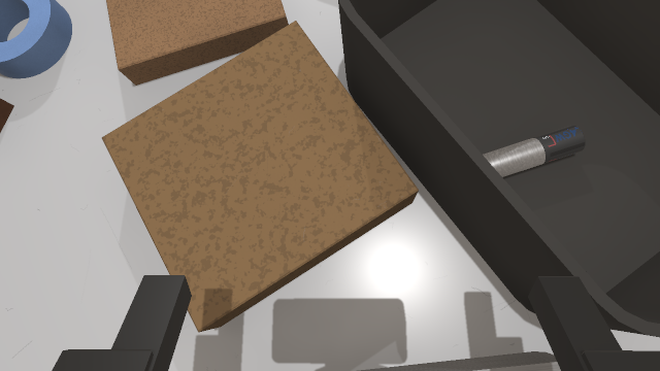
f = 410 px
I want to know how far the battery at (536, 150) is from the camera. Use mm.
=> 202 mm.
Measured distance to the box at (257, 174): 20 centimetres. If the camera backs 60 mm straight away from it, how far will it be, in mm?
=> 260 mm.
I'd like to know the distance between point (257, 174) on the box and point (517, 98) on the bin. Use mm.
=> 148 mm.
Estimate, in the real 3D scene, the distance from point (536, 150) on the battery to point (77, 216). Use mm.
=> 254 mm.
